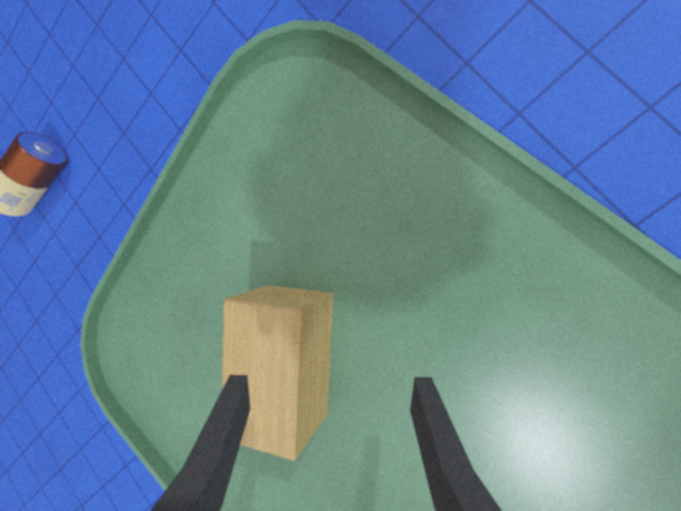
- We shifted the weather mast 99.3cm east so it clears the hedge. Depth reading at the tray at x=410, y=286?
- 15cm
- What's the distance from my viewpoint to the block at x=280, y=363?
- 13.1cm
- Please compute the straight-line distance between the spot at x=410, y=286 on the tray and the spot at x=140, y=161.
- 17.1cm
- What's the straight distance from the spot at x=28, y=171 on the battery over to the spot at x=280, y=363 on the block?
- 19.9cm
